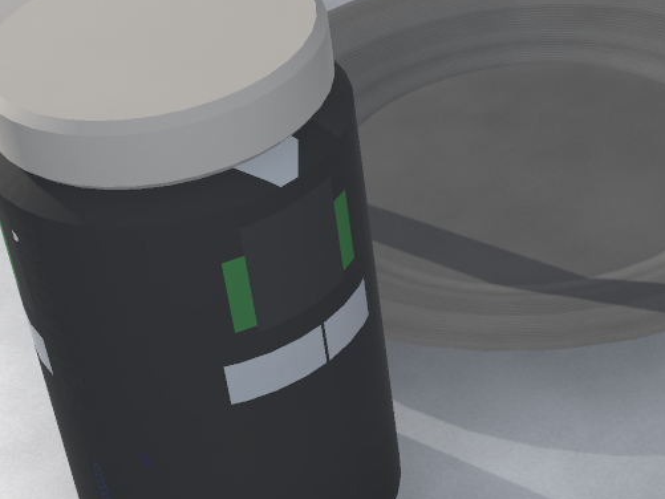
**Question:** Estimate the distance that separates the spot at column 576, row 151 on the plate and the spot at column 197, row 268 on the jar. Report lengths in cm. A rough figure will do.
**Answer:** 21

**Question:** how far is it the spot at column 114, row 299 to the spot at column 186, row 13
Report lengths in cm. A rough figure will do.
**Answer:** 6

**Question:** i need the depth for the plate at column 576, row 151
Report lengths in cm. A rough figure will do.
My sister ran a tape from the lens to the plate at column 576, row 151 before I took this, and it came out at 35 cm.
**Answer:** 35

